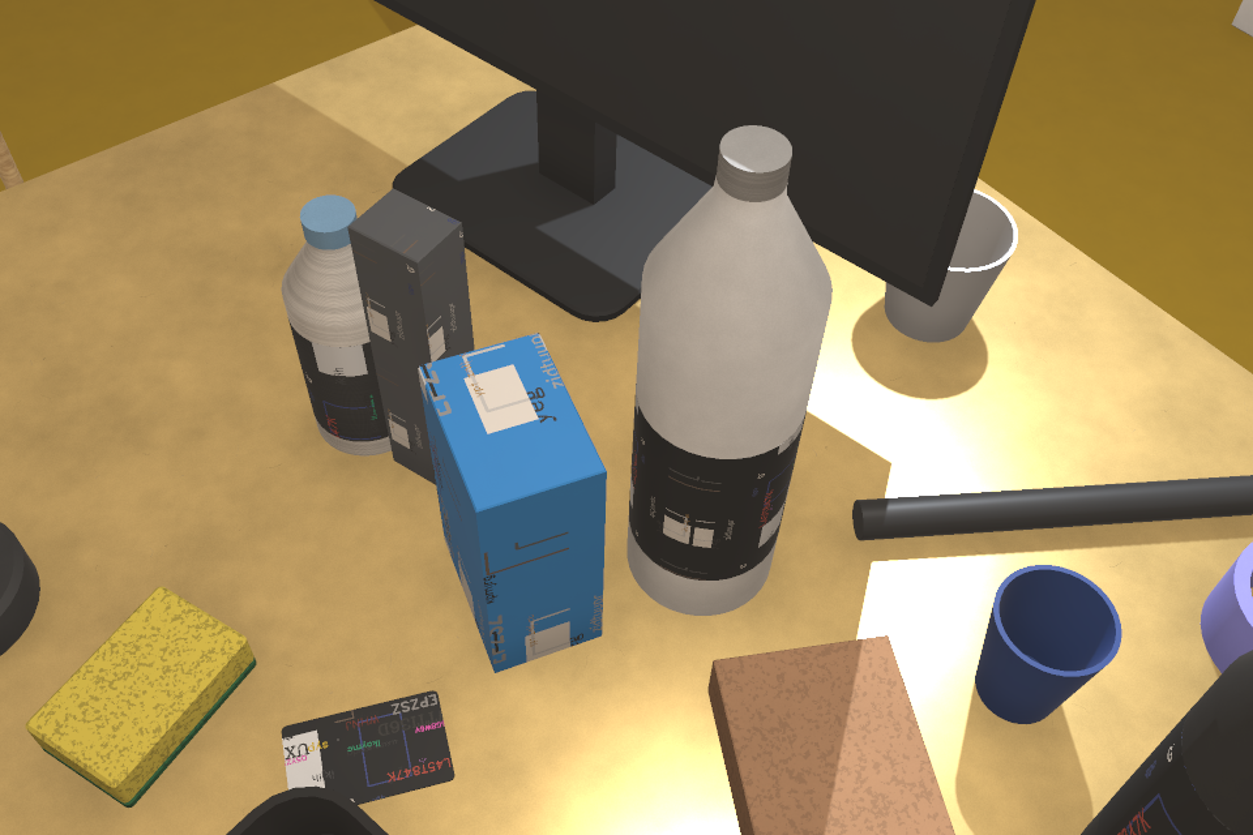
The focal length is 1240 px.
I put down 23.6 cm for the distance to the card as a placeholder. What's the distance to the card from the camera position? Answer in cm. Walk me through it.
Actual size: about 5.2 cm
Edge pixels: (355, 709), (377, 799)
Size in pixels = sqrt((377 - 355)^2 + (799 - 709)^2) = 93 px
Distance from the camera = focal length * actual size / size in pixels = 1240 * 5.2 / 93 = 69.3 cm
